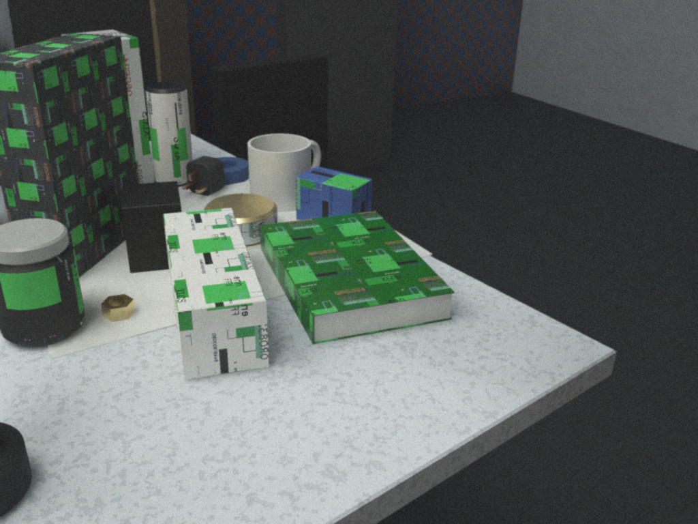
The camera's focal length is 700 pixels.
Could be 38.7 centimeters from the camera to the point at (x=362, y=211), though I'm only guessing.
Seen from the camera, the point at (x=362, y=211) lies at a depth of 84.5 centimeters.
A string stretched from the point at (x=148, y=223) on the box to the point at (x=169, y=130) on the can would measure 24.8 centimeters.
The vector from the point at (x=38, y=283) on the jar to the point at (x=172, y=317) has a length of 12.5 centimeters.
